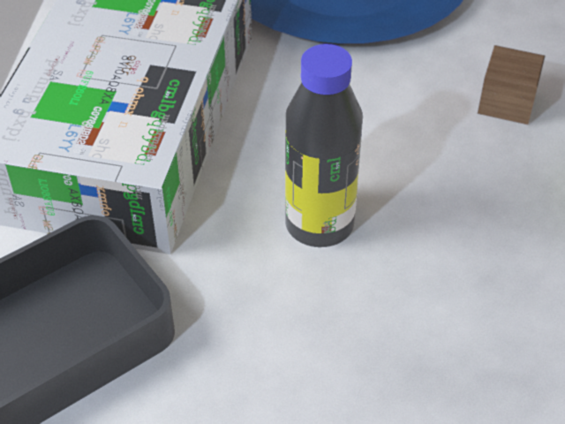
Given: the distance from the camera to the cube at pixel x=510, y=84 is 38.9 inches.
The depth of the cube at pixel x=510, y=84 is 38.9 inches.
